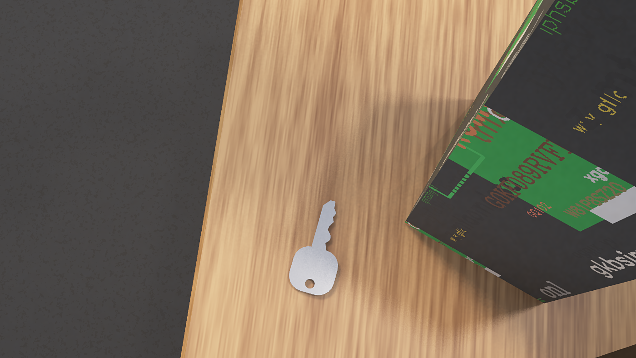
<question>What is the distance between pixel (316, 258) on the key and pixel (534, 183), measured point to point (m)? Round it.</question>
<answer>~0.12 meters</answer>
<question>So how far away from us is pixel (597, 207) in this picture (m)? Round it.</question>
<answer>~0.17 meters</answer>
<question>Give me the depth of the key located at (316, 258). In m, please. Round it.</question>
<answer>~0.27 meters</answer>
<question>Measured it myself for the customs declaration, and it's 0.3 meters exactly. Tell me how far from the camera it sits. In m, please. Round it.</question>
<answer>0.3 meters</answer>
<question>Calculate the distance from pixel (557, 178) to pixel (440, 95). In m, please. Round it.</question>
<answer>~0.15 meters</answer>
